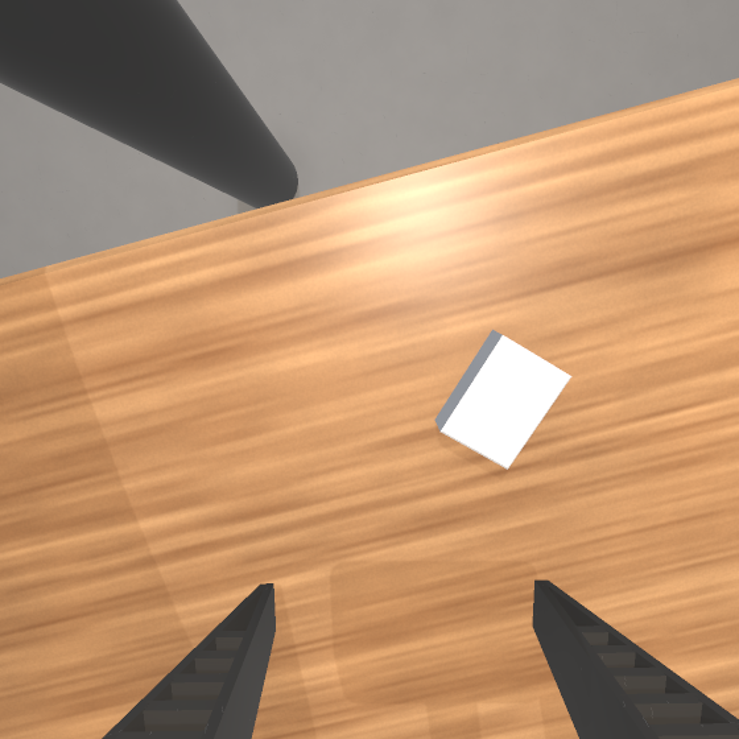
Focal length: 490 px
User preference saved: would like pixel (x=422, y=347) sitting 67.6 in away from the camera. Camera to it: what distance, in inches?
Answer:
~5.3 in
